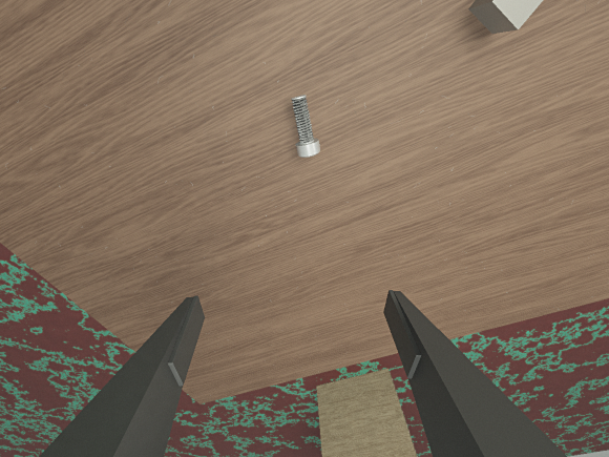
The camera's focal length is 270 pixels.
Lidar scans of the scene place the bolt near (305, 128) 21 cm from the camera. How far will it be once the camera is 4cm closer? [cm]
17

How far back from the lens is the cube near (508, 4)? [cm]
17

